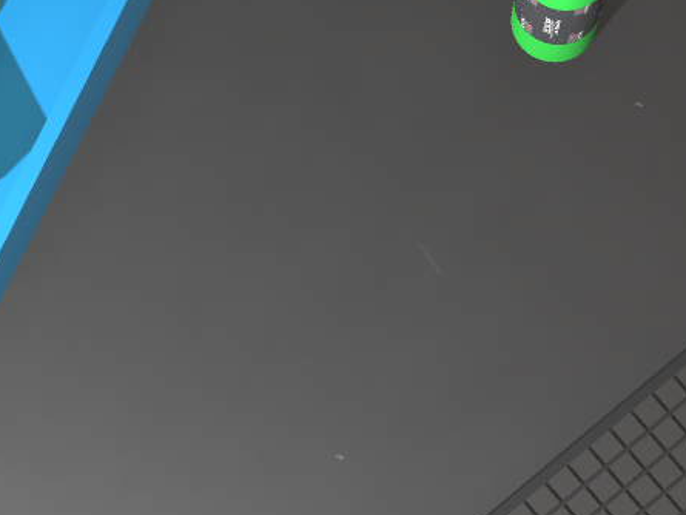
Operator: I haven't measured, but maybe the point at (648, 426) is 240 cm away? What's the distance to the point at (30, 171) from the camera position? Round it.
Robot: 202 cm
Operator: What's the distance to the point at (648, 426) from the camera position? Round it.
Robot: 204 cm
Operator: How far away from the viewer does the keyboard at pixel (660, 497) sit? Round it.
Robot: 203 cm
